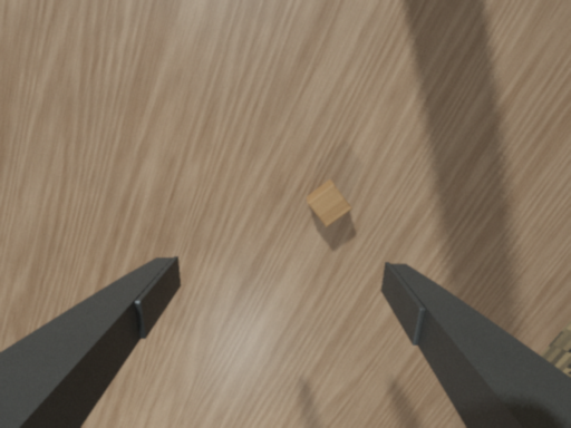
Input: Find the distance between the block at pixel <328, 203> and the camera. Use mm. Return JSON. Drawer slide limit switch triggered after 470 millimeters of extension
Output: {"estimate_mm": 235}
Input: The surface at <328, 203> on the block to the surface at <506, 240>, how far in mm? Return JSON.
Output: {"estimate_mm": 182}
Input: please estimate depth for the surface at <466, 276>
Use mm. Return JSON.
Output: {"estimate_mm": 279}
